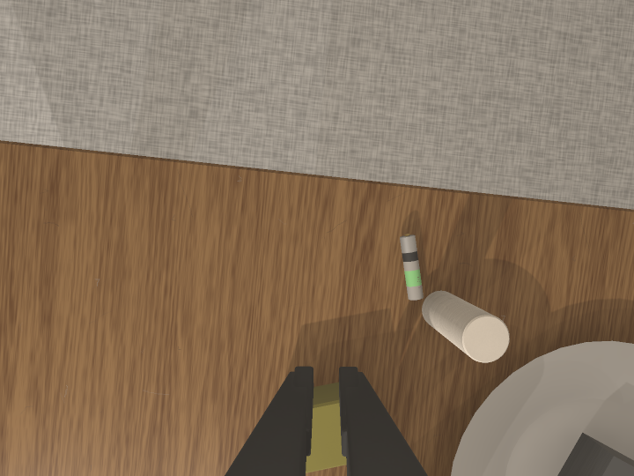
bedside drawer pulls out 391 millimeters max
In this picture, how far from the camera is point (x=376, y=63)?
Approximately 1086 millimeters.
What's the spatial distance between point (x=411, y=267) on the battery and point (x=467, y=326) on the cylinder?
Approximately 73 millimeters.
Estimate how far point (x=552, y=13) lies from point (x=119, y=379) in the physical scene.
Approximately 1205 millimeters.
